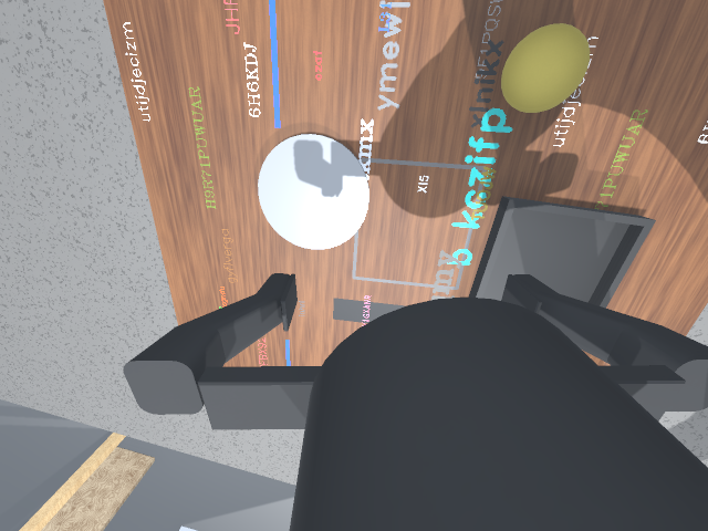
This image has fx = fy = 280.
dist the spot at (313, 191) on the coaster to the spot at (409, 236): 81 mm.
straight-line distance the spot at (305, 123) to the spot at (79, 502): 2517 mm.
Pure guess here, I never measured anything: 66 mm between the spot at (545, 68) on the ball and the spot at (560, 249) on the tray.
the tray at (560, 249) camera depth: 207 mm.
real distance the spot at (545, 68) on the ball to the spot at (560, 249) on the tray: 123 mm.
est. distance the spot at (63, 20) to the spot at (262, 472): 474 mm.
